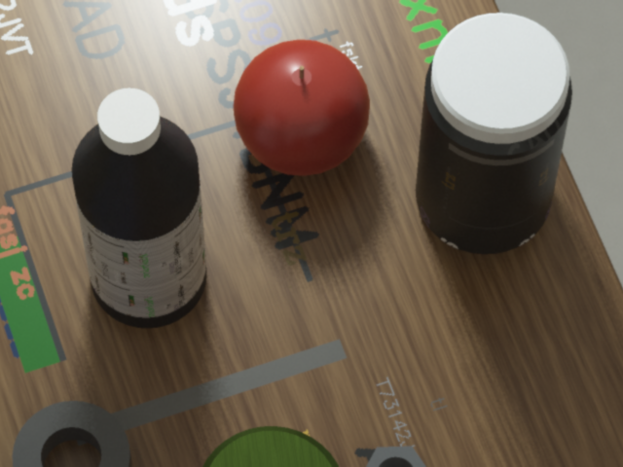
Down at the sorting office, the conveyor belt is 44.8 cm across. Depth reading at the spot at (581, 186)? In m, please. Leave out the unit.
2.52

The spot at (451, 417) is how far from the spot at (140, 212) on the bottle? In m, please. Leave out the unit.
0.22

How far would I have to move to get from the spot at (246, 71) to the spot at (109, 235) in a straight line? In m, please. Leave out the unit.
0.16

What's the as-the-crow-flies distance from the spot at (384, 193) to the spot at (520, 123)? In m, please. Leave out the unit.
0.16

